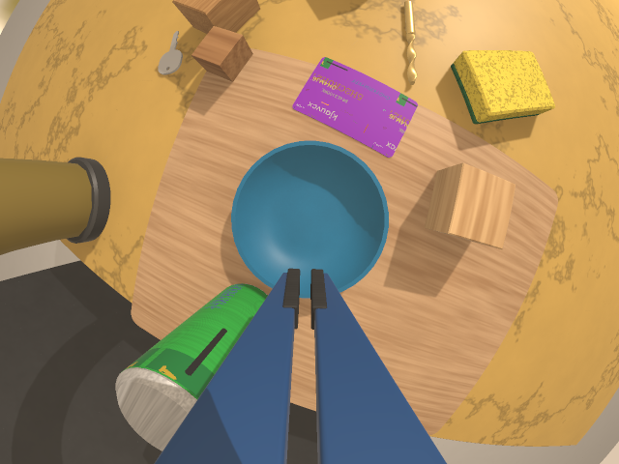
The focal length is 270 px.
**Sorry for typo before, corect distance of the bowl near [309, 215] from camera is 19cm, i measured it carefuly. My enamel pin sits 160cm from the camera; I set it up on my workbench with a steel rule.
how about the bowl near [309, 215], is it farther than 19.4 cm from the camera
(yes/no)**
No

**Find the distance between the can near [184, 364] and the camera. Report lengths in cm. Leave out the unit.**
8.8

